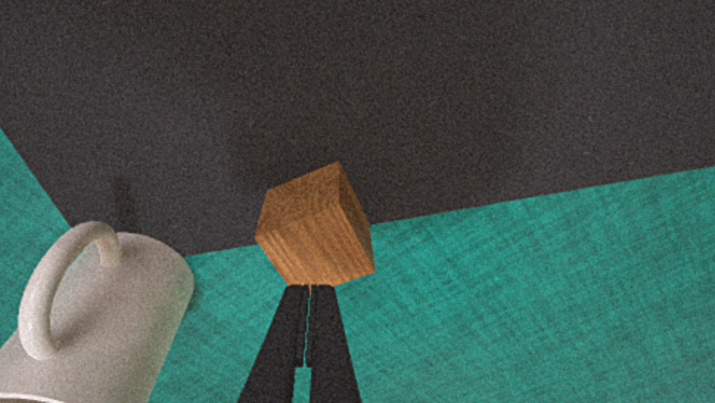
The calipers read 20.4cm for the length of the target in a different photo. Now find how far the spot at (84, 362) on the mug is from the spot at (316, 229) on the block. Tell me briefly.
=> About 11.2cm.
